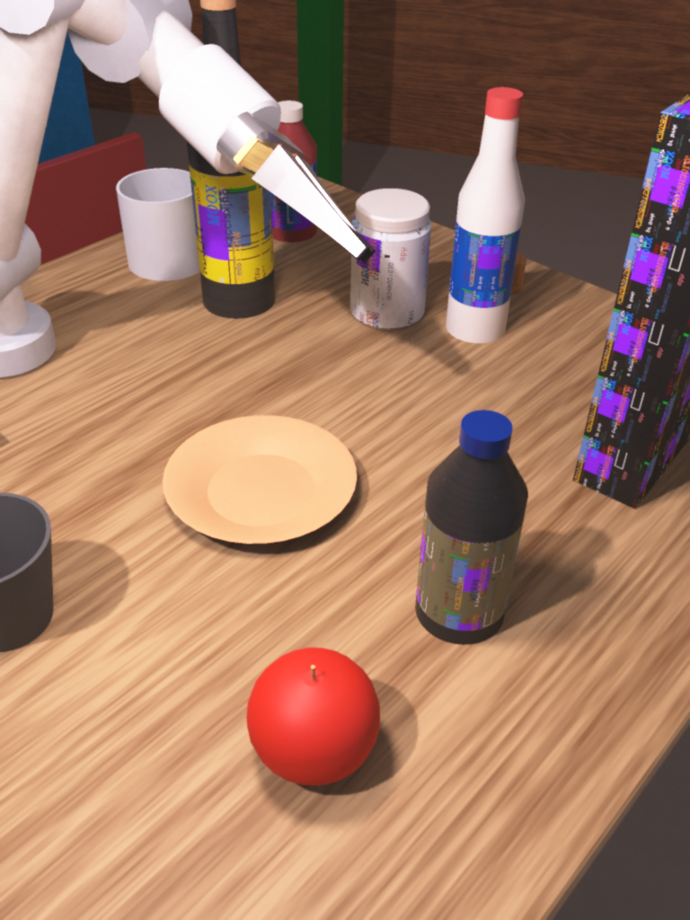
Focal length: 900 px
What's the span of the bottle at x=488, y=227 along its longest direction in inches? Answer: 9.2
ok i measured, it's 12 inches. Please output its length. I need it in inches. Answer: 12
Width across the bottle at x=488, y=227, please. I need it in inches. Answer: 3
